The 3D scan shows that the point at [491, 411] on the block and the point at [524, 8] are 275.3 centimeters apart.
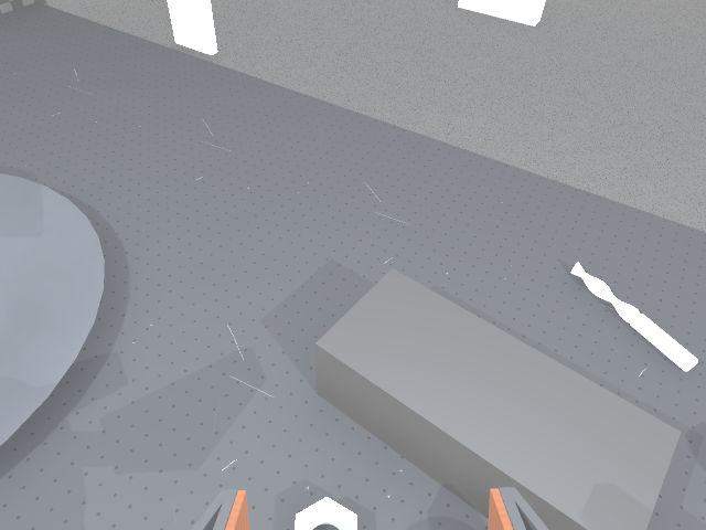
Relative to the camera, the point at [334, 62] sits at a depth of 221.8 centimeters.
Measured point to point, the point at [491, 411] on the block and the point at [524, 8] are 275.3 centimeters apart.
